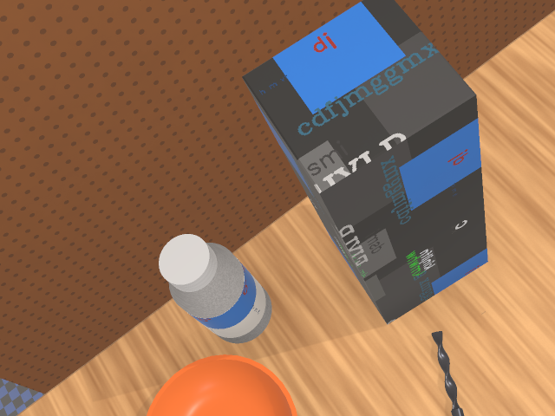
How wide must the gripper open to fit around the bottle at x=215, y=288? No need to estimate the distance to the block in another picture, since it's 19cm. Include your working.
Depth ≈ 45.2 cm
Edges: (189, 313), (239, 263)
Apparent size = √((239 - 189)² + (313 - 263)²) = 71 px
Focal length ≈ 780 px
True size = depth × apparent size / focal length = 45.2 × 71 / 780 = 4.1 cm
